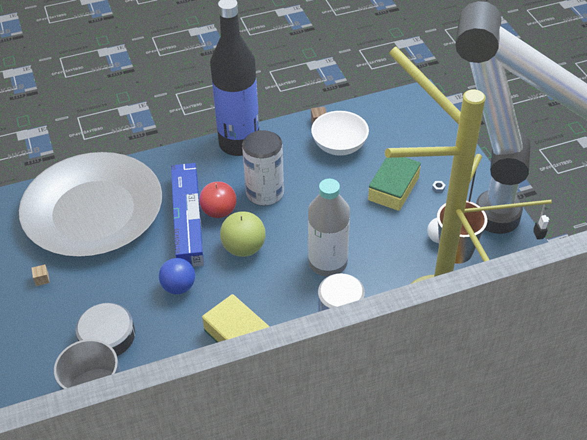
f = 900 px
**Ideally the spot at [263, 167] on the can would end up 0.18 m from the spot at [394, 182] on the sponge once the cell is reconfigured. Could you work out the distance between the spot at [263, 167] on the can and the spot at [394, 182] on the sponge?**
I'd say 0.23 m.

